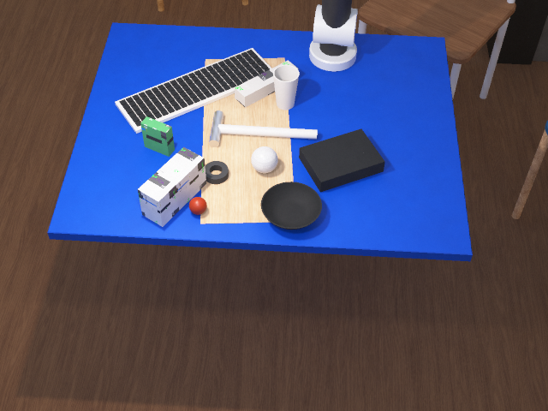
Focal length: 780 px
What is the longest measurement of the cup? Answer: 12 centimeters
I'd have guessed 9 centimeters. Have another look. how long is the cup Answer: 12 centimeters
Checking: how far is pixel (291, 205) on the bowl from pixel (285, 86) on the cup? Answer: 34 centimeters
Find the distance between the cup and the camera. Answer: 203 centimeters
